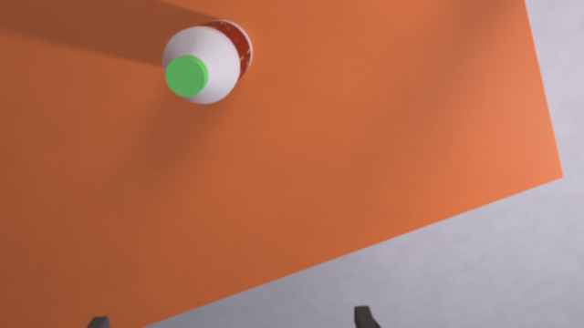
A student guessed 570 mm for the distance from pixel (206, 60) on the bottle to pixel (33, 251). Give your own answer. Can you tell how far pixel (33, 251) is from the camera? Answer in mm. 550 mm
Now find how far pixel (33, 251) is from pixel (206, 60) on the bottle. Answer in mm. 441 mm
